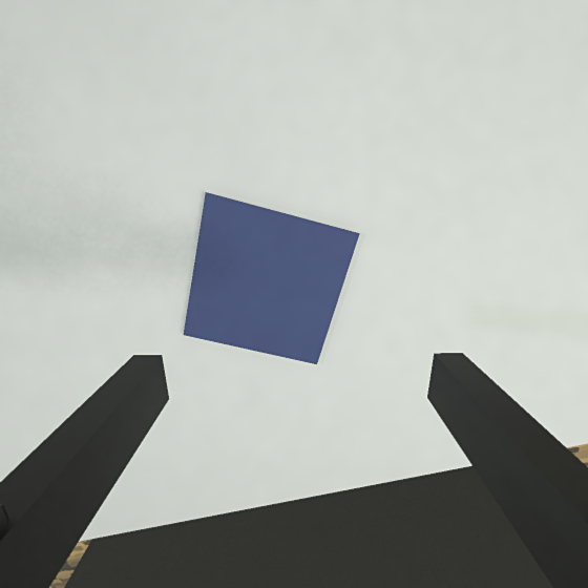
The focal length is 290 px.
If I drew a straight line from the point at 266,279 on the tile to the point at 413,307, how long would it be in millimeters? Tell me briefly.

About 101 mm apart.

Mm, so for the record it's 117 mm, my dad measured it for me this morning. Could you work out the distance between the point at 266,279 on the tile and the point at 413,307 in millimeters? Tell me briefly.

It comes to 117 mm.

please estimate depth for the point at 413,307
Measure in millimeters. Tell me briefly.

230 mm from the camera.

